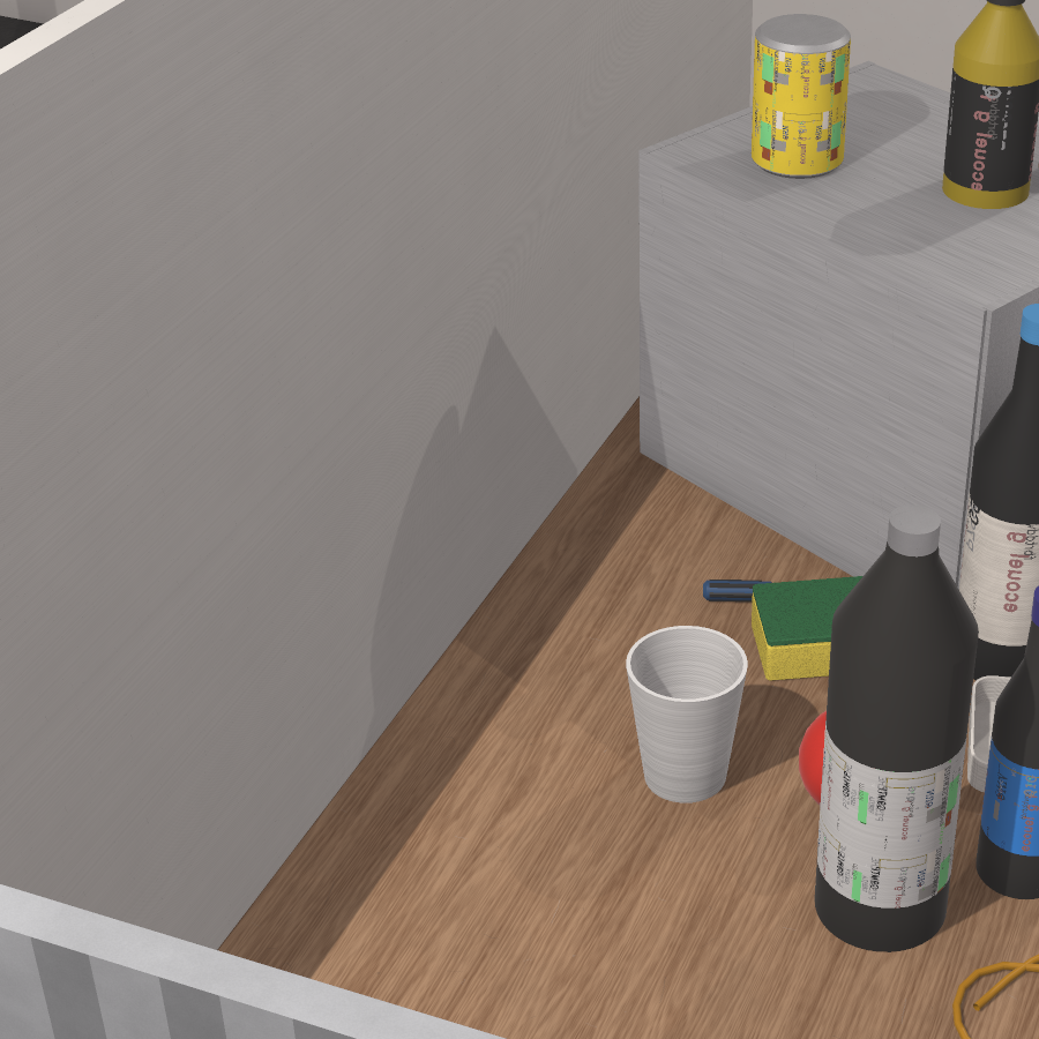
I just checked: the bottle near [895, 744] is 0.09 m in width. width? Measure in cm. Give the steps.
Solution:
Actual size = 9.0 cm (given)
No estimate is needed, so the answer is 9.0 cm.
